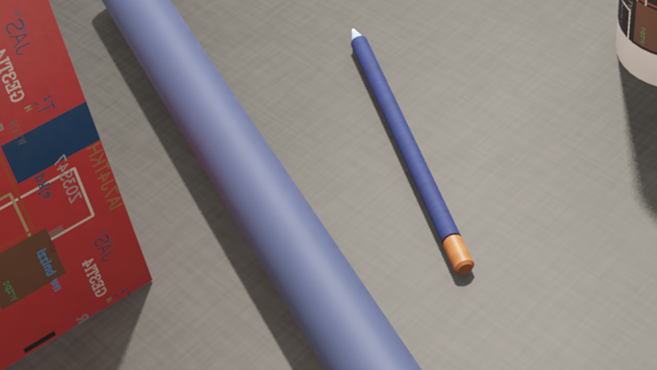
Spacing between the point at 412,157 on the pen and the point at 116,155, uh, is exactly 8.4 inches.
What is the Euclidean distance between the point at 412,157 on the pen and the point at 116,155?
8.4 inches
